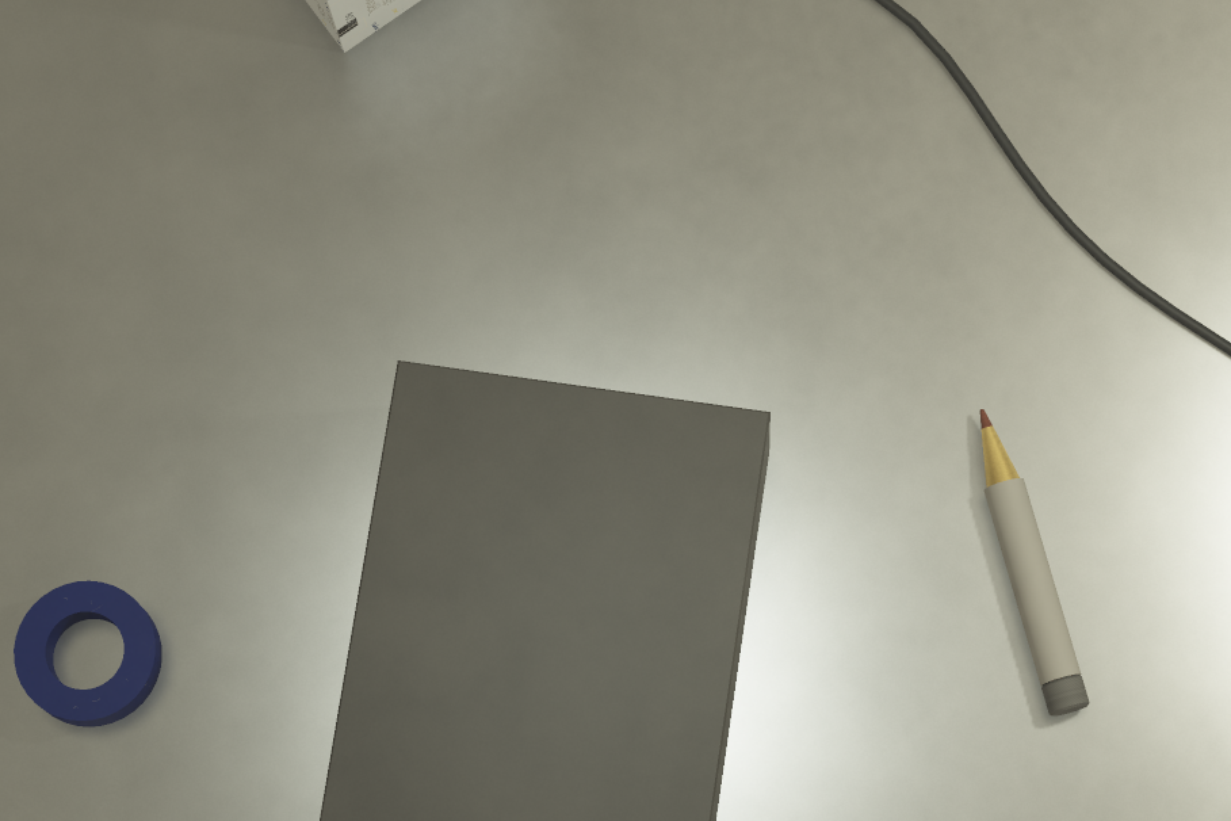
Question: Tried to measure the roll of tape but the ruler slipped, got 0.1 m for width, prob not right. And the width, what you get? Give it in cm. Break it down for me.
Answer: Distance from the camera ≈ 159.0 cm
Opposite edges: (30, 610), (146, 697)
Apparent size = √((146 − 30)² + (697 − 610)²) = 145 px
Focal length ≈ 3900 px
Actual size = distance from the camera × apparent size ÷ focal length = 159.0 × 145 ÷ 3900 = 5.9 cm
